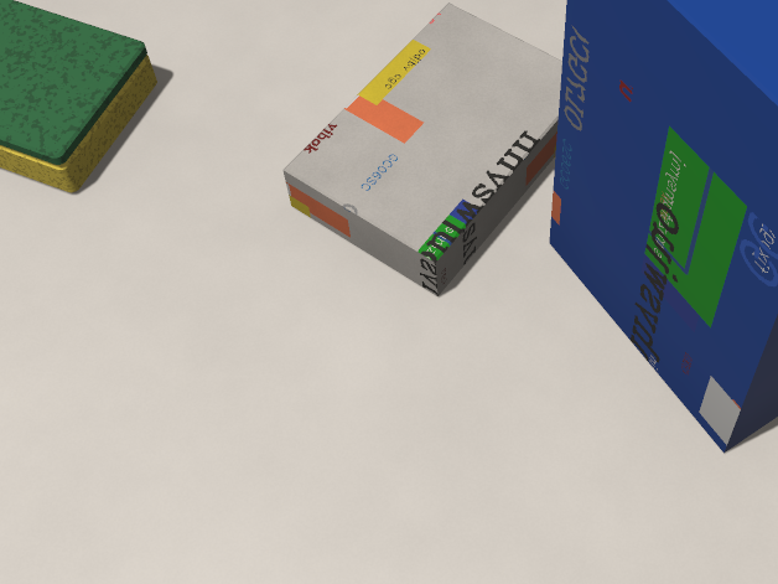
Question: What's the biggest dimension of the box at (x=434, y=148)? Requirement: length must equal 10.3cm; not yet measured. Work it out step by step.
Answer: Depth ≈ 44.3 cm
Edges: (352, 243), (521, 41)
Size in pixels = √((521 - 352)² + (243 - 41)²) = 263 px
Focal length ≈ 1210 px
True size = depth × size in pixels / focal length = 44.3 × 263 / 1210 = 9.6 cm
